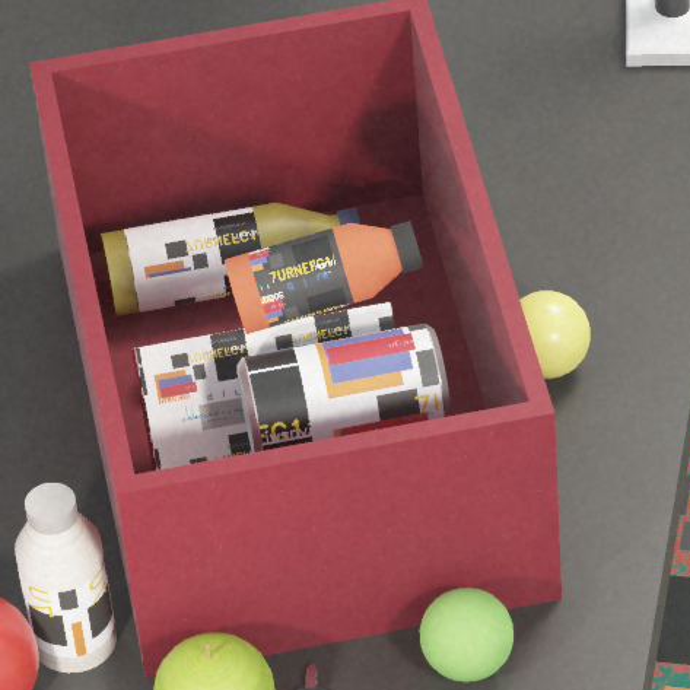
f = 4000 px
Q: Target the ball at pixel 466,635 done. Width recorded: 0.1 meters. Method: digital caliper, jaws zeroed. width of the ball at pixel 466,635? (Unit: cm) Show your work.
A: Real size = 10.0 cm, as given
So the width is 10.0 cm.
